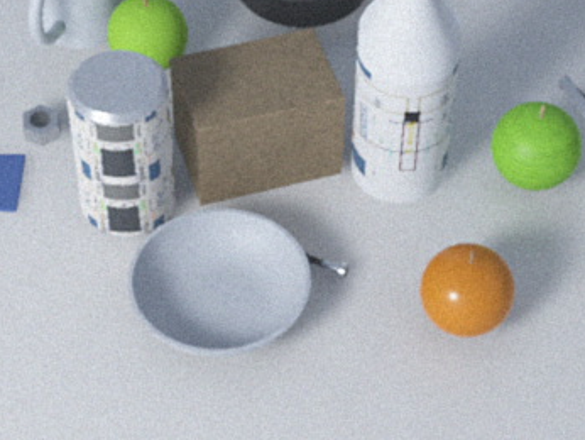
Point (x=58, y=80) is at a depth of 127.7 cm.
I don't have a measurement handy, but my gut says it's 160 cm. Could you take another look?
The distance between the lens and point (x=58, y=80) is 127.7 cm.
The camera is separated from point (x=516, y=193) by 121 cm.
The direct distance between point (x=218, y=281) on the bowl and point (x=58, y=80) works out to 22.9 cm.
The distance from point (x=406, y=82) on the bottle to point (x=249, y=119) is 11.1 cm.
